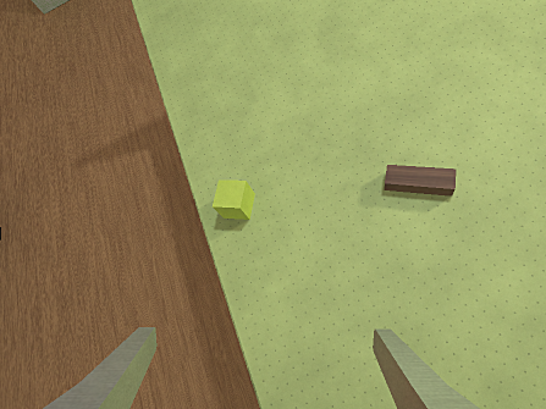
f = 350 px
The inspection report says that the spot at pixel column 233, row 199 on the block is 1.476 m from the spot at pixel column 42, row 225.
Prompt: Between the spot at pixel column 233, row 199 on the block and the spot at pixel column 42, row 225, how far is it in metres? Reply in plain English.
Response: Using the given value, 1.476 m.

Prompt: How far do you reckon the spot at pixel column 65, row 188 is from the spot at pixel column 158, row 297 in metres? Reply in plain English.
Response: Straight line: 0.74 m.

